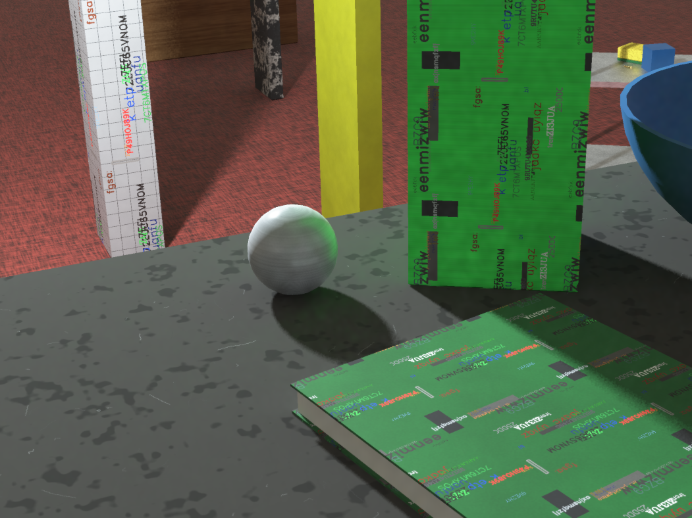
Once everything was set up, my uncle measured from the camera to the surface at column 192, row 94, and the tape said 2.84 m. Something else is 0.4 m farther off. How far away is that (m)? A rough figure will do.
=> 3.24 m
